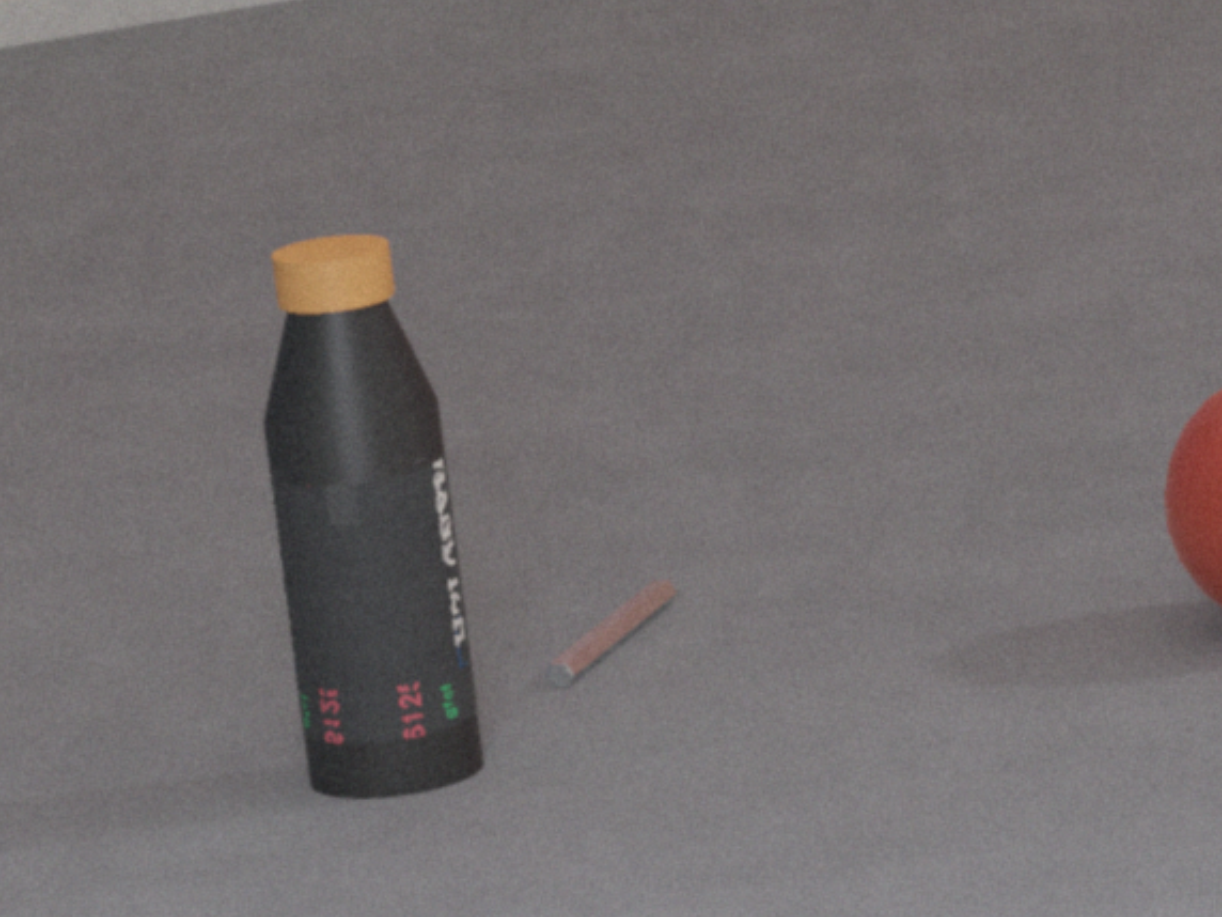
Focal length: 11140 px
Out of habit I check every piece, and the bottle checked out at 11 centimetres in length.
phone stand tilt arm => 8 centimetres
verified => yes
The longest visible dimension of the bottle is 11 centimetres.
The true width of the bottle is 3 centimetres.
